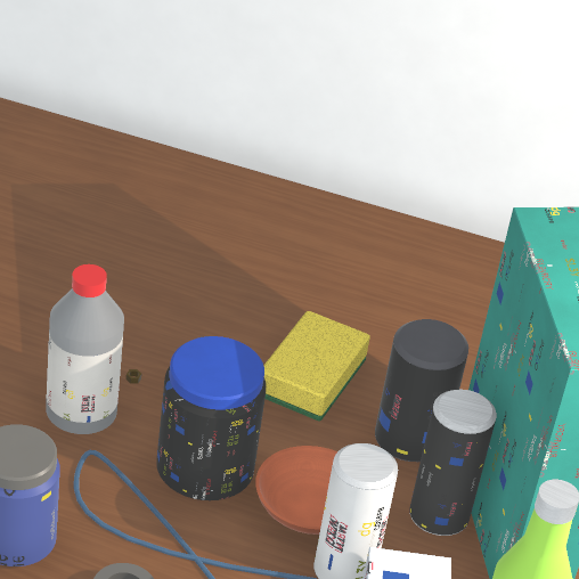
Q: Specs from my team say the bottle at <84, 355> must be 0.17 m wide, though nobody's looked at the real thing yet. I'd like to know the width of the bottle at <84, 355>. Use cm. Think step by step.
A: Distance ≈ 178.6 cm
Edges: (49, 347), (121, 351)
Span in the image = √((121 - 49)² + (351 - 347)²) = 72 px
Focal length ≈ 2010 px
Real span = distance · span in the image / focal length = 178.6 · 72 / 2010 = 6.4 cm
